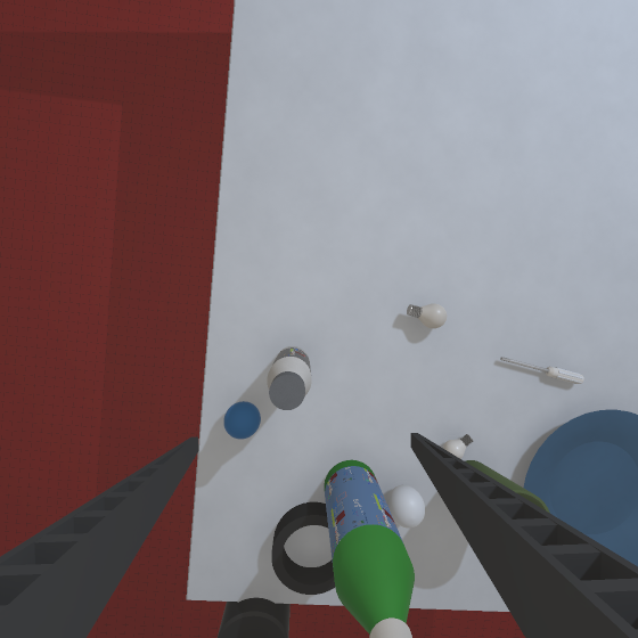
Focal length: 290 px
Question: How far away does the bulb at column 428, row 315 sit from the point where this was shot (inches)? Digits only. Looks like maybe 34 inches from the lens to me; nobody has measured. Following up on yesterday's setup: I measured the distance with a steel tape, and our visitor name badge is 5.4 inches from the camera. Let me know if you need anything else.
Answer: 13.8

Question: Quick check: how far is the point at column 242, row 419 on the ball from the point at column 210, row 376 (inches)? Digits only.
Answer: 2.9

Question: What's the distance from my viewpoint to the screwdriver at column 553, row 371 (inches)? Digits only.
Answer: 14.9

